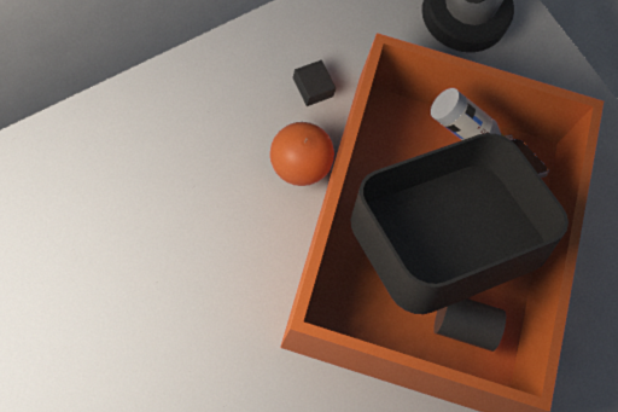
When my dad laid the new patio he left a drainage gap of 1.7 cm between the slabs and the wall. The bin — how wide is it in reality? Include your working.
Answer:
Depth ≈ 102.3 cm
Endpoints: (367, 256), (543, 184)
Apparent size = √((543 - 367)² + (256 - 184)²) = 190 px
Focal length ≈ 880 px
Actual size = depth · apparent size / focal length = 102.3 · 190 / 880 = 22.1 cm
